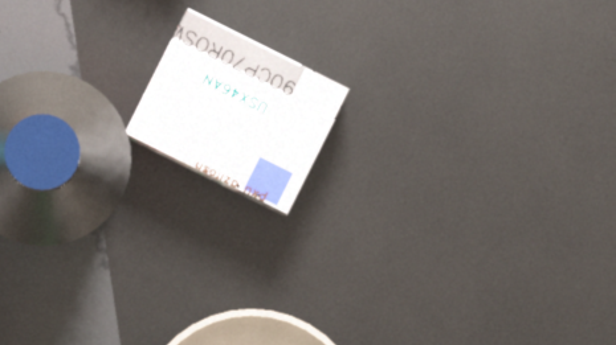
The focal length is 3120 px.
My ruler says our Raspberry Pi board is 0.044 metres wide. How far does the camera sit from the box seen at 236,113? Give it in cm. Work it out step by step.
Actual span ≈ 8.7 cm
Endpoints: (155, 72), (316, 152)
Apparent span = √((316 - 155)² + (152 - 72)²) = 180 px
Depth = focal length · actual span / apparent span = 3120 · 8.7 / 180 = 150.8 cm
